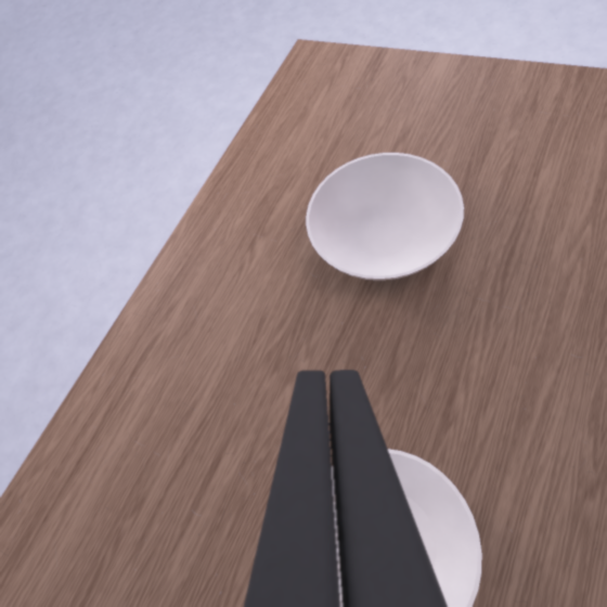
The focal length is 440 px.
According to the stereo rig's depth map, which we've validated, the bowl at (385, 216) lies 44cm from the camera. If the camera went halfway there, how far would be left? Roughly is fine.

22cm

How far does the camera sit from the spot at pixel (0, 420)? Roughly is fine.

132cm

